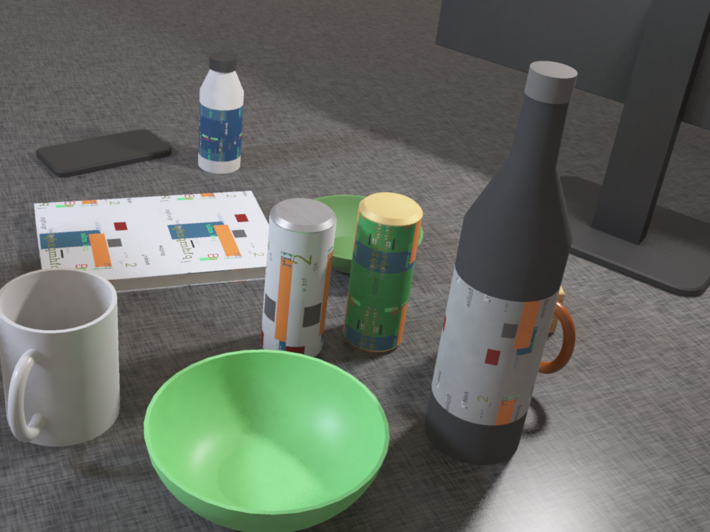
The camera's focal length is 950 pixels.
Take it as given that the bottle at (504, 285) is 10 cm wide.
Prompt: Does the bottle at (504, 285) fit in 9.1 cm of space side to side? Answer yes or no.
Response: No

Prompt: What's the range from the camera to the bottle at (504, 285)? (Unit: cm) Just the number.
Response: 87.2

